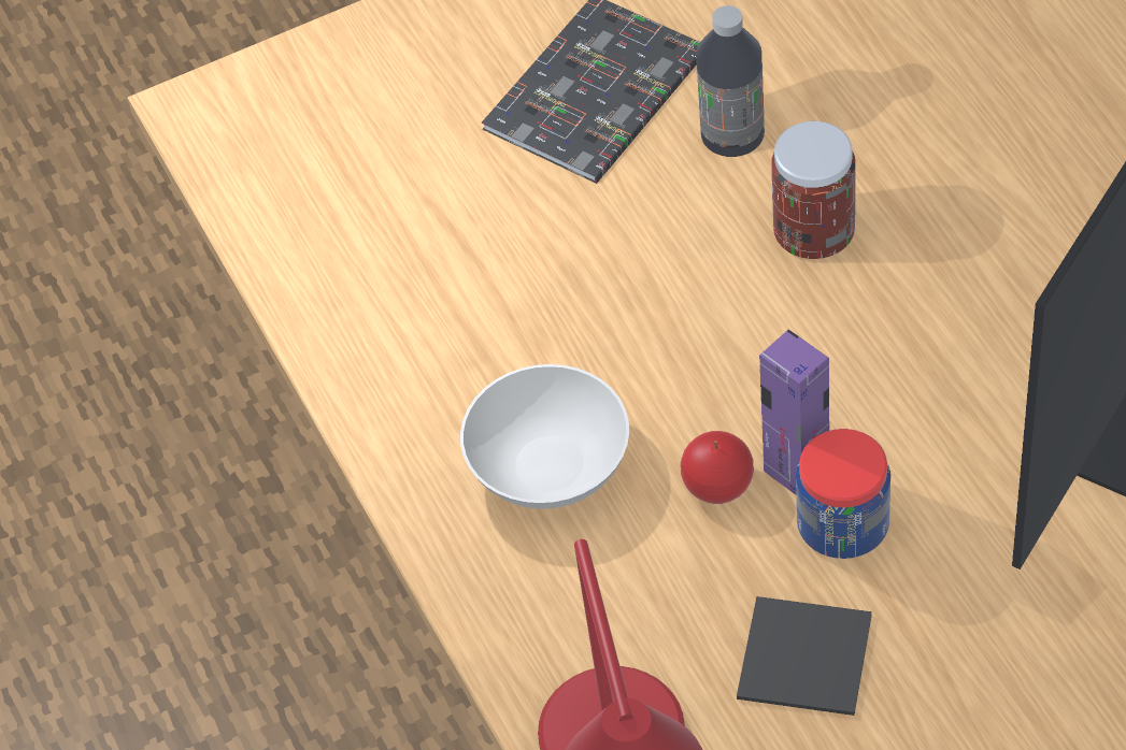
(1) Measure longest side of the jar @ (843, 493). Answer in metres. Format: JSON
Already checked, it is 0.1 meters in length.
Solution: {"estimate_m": 0.1}
